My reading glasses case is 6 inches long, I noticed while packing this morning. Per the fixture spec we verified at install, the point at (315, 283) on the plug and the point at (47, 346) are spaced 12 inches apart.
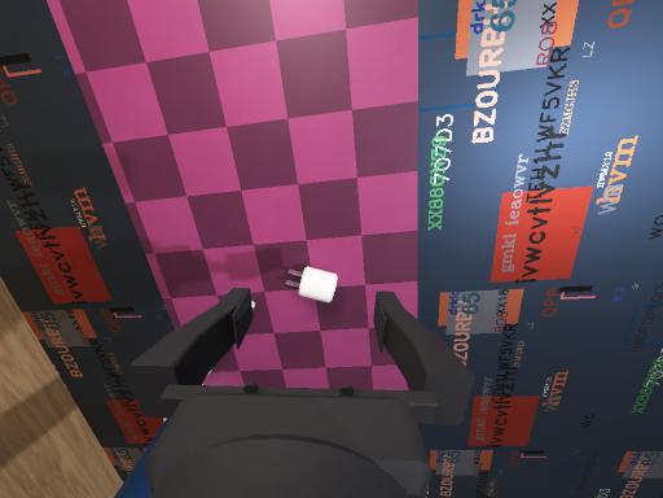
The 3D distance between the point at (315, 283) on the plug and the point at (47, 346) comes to 12 inches.
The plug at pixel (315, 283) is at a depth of 8 inches.
